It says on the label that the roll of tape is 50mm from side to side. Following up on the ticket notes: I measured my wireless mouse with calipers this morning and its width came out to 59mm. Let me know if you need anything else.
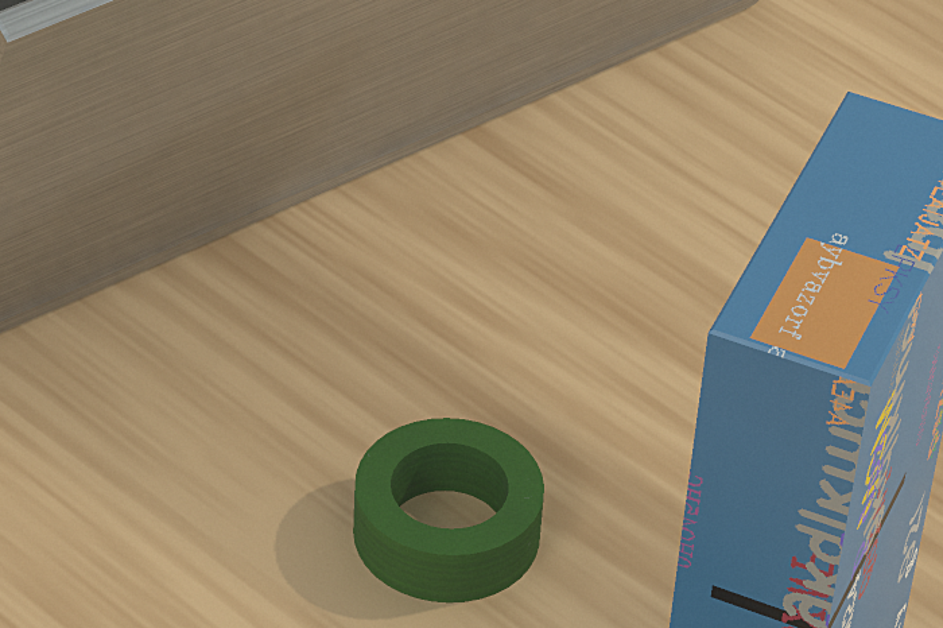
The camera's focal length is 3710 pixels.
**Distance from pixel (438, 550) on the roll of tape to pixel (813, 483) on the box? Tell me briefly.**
Straight line: 176mm.

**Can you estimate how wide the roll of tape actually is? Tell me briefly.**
50mm

